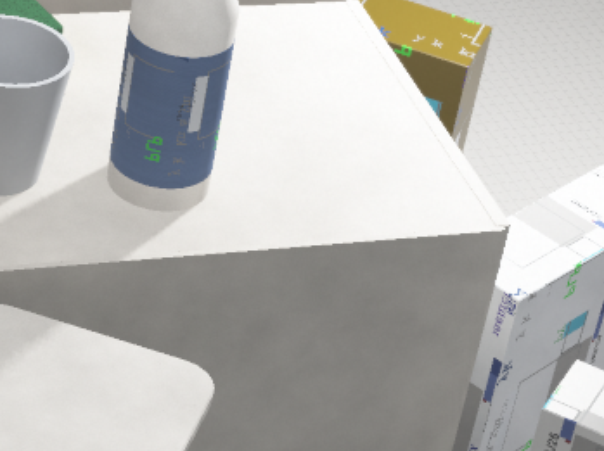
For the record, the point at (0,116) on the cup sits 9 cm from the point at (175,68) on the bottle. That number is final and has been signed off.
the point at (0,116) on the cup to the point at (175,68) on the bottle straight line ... 9 cm
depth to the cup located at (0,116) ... 124 cm
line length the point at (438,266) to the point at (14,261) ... 23 cm
